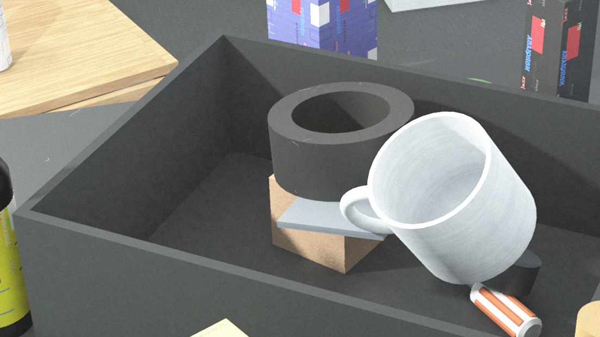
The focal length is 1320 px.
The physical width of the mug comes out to 11.8 centimetres.
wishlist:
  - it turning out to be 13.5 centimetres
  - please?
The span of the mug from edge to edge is 11.8 centimetres.
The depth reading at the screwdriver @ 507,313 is 96.8 centimetres.
